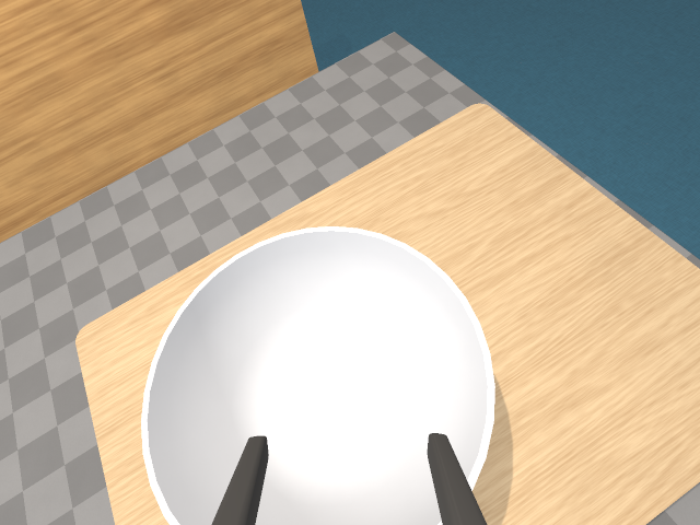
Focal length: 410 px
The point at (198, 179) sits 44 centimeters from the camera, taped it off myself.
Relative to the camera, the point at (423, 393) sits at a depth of 28 centimeters.
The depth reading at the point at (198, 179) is 44 centimeters.
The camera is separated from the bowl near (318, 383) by 30 centimeters.
